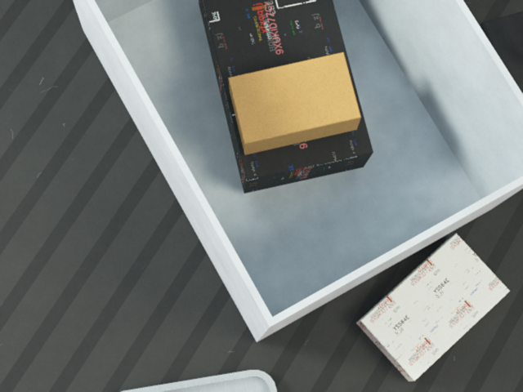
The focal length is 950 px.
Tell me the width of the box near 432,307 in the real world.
I'd say 8.3 centimeters.

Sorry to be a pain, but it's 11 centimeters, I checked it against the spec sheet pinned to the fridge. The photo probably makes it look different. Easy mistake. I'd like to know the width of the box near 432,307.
11 centimeters, as you mentioned.

